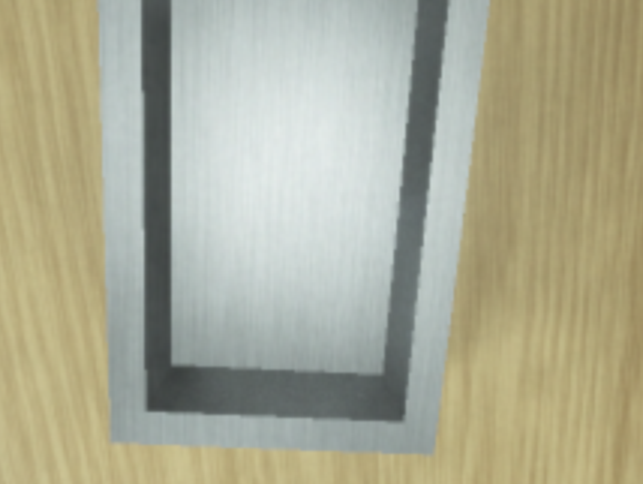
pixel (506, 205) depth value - 15 centimetres.
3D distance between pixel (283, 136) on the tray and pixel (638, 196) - 8 centimetres.
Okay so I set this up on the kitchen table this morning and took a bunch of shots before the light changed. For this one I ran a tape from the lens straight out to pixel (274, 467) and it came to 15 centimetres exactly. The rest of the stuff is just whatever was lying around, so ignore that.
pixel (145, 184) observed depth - 11 centimetres.
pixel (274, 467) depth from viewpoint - 15 centimetres.
